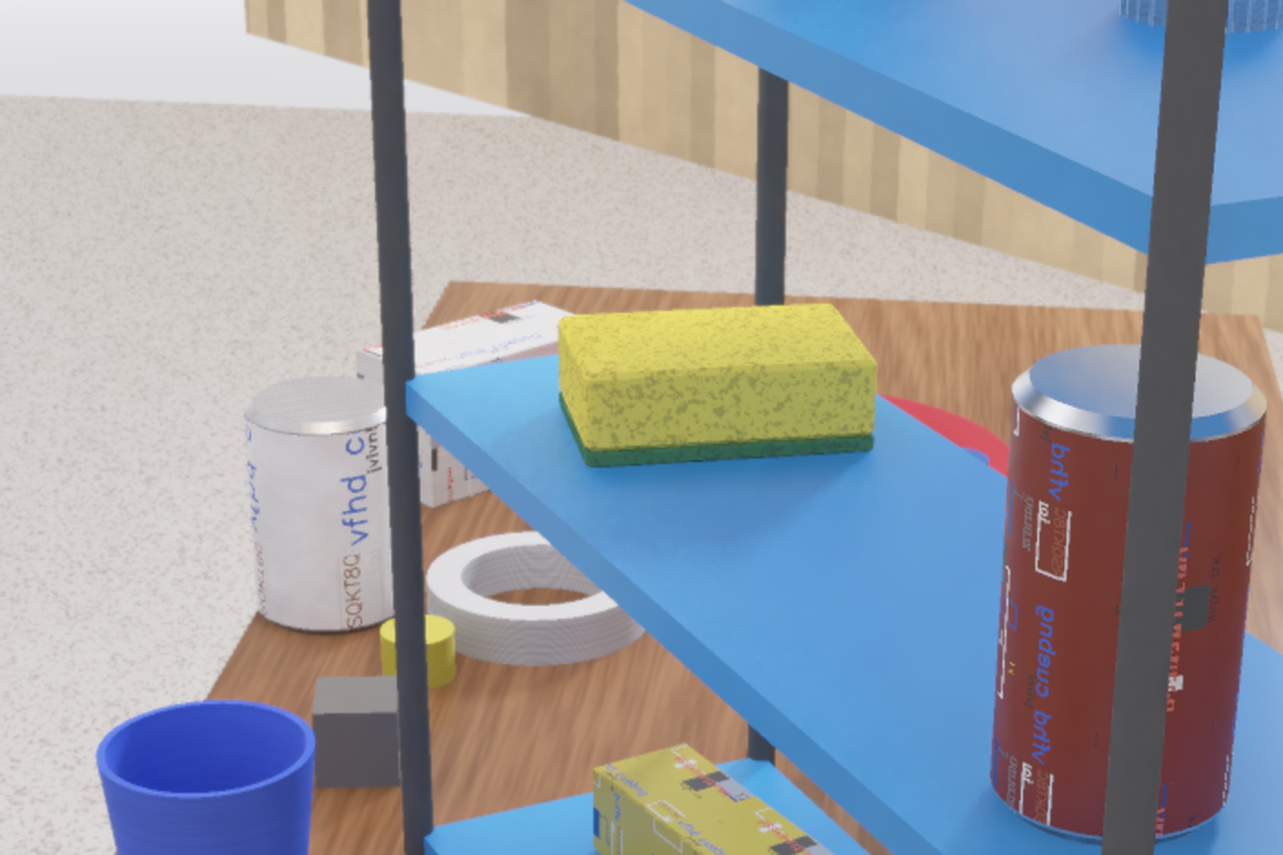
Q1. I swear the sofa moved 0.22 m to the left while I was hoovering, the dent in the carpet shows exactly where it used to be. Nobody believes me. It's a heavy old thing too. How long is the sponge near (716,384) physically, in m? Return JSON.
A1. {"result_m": 0.114}

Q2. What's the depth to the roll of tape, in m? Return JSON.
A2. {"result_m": 1.31}

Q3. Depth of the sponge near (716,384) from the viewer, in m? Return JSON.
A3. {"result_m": 0.976}

